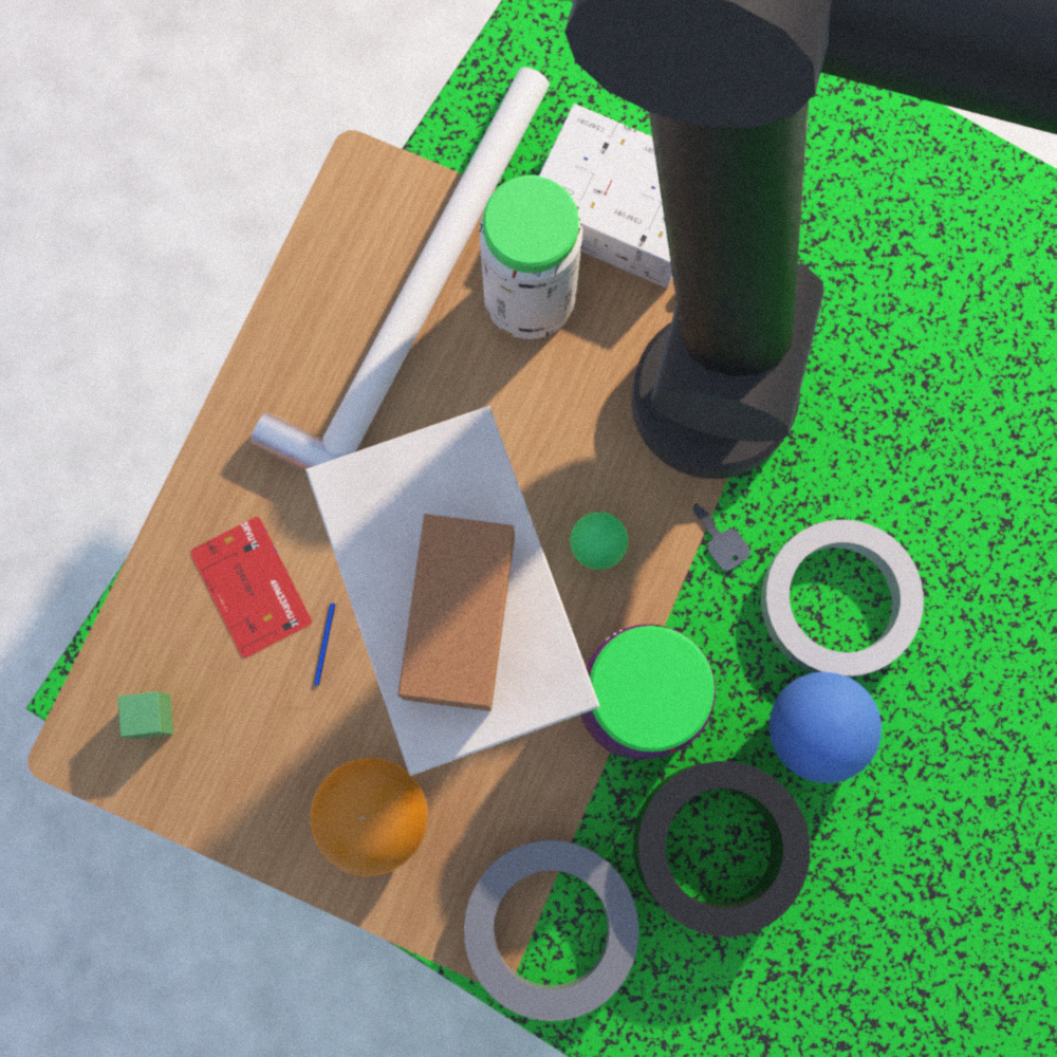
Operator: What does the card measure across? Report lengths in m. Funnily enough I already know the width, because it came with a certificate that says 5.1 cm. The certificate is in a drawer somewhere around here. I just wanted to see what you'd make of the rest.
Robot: 0.051m
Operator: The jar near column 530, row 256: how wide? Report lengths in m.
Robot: 0.059m
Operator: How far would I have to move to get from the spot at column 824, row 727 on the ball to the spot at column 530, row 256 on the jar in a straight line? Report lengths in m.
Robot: 0.333m
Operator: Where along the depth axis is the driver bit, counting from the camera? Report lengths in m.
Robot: 0.959m
